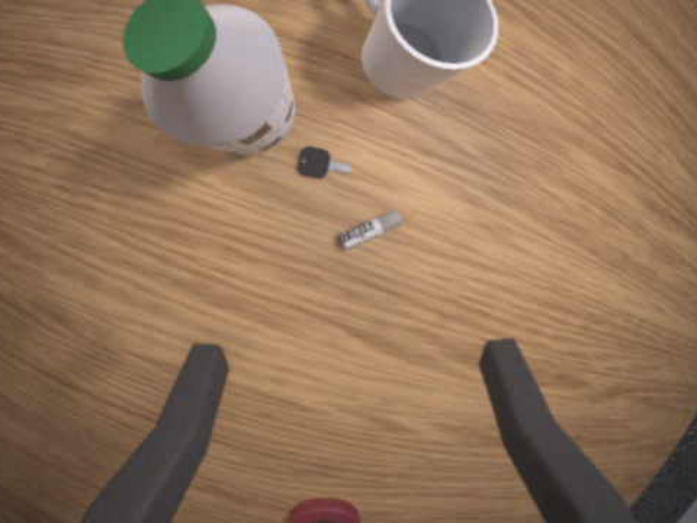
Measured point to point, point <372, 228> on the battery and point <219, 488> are 34.9 cm apart.
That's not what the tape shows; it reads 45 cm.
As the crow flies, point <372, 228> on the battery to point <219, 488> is 45 cm.
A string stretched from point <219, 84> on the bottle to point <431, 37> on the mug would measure 27.9 cm.
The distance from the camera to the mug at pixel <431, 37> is 33.5 cm.
